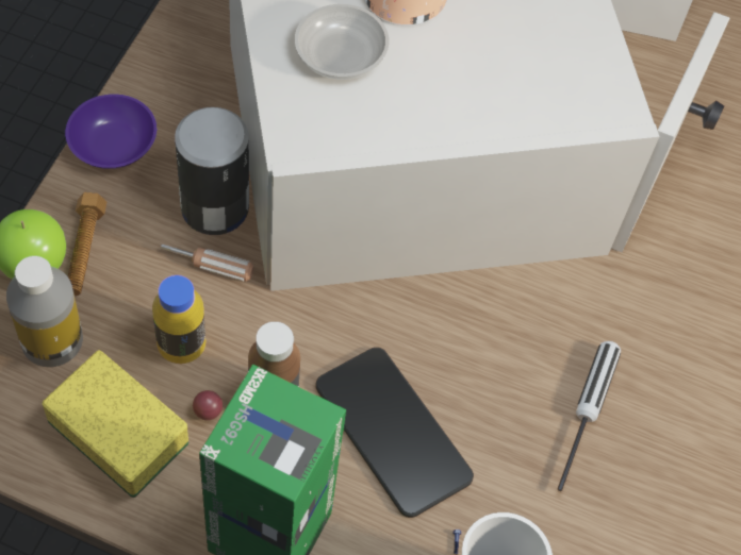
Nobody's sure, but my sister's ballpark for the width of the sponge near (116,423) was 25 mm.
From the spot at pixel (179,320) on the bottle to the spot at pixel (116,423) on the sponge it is 103 mm.
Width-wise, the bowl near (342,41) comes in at 79 mm.
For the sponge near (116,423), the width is 76 mm.
